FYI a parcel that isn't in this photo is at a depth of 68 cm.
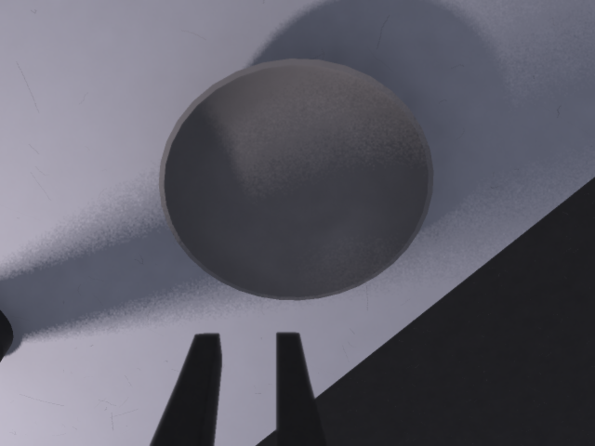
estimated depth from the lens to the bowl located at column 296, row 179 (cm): 31
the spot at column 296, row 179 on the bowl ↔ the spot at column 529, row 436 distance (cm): 176
